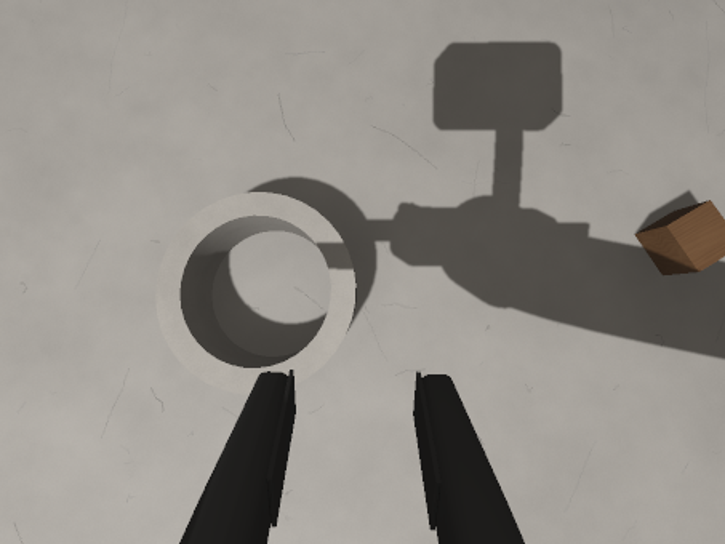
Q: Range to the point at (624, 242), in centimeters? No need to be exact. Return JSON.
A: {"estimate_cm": 27}
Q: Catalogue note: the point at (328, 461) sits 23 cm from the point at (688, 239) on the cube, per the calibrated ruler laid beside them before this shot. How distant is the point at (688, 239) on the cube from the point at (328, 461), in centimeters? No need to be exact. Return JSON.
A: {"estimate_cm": 23}
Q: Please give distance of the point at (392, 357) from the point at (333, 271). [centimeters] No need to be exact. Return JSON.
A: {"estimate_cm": 7}
